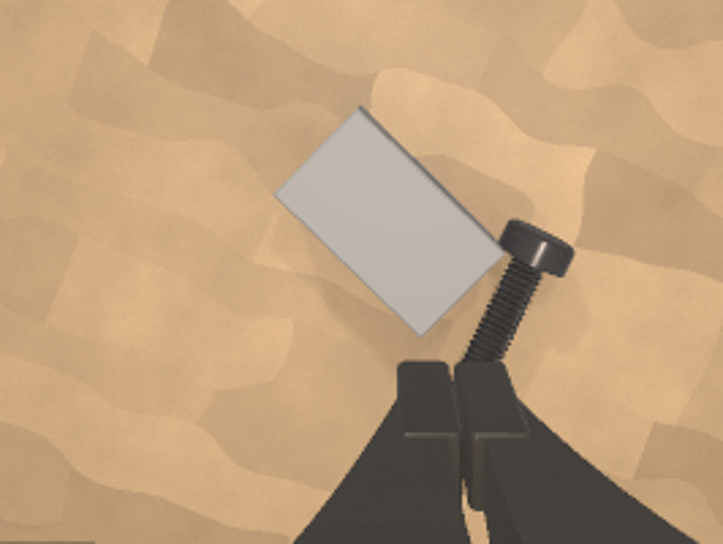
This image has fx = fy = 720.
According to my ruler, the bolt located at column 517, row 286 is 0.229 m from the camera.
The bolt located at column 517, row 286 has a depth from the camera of 0.229 m.
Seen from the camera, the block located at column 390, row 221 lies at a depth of 0.21 m.
